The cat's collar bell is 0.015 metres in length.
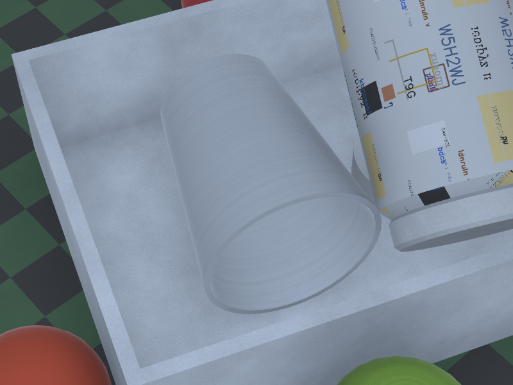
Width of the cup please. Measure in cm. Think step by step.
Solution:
Distance from the camera ≈ 54.4 cm
Endpoints: (182, 200), (339, 159)
Apparent size = √((339 - 182)² + (200 - 159)²) = 162 px
Focal length ≈ 1160 px
Real size = distance from the camera × apparent size / focal length = 54.4 × 162 / 1160 = 7.6 cm
